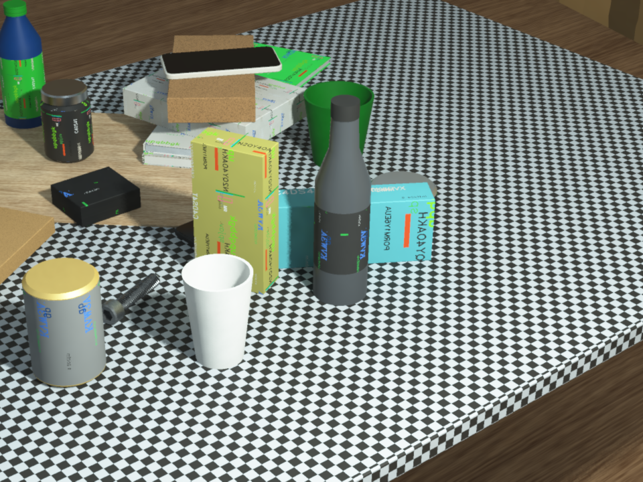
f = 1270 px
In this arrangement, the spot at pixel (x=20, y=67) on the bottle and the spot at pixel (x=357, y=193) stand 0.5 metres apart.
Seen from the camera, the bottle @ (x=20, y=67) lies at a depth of 1.39 metres.
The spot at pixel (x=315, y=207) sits 1.1 metres from the camera.
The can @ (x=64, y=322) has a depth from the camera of 0.98 metres.
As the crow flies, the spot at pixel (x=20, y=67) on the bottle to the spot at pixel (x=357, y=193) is 0.5 metres.
